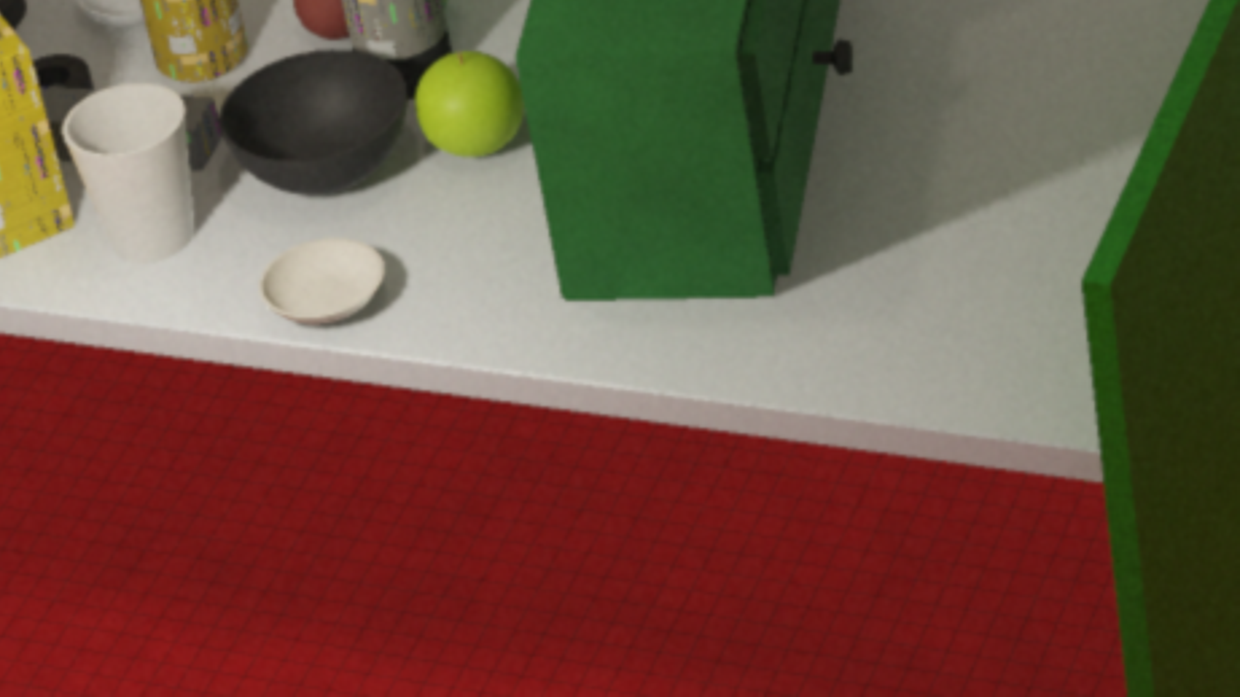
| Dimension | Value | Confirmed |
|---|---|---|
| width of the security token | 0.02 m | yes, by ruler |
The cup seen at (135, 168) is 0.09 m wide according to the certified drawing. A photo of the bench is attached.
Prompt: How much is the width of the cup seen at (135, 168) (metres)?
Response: 0.09

